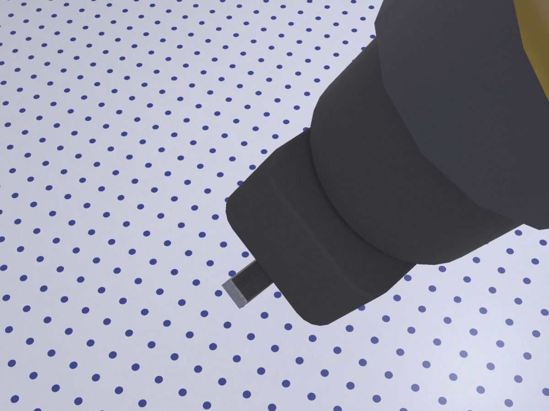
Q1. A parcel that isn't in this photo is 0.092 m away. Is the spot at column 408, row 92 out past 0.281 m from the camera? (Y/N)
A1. N

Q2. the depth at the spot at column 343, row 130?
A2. Roughly 0.198 m

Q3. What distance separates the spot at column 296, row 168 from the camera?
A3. Roughly 0.211 m

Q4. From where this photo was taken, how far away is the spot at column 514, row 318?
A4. Roughly 1.627 m

